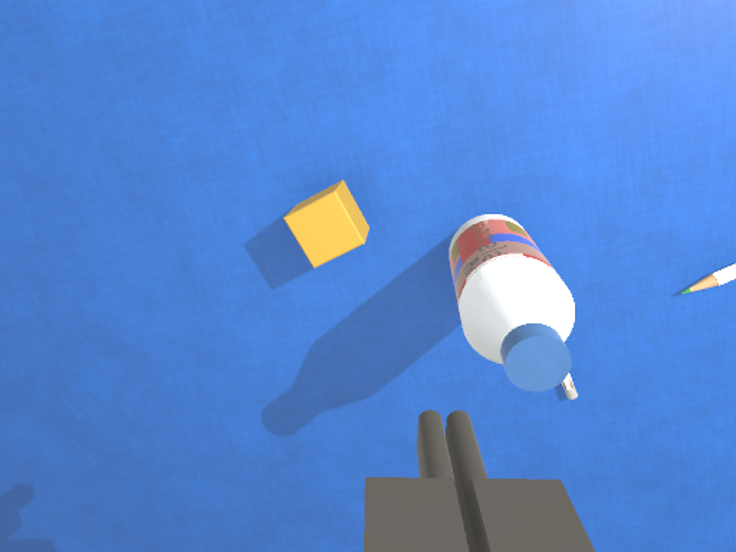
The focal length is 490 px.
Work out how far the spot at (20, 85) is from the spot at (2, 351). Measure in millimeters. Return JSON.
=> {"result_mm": 243}
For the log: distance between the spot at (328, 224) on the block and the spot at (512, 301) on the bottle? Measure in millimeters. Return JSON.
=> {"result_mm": 140}
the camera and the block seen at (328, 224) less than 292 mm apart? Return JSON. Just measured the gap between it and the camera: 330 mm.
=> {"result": false}
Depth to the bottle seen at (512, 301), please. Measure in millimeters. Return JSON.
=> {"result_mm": 245}
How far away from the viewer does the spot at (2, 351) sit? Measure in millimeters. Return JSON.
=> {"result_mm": 446}
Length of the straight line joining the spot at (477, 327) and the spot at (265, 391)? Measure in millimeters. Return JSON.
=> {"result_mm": 245}
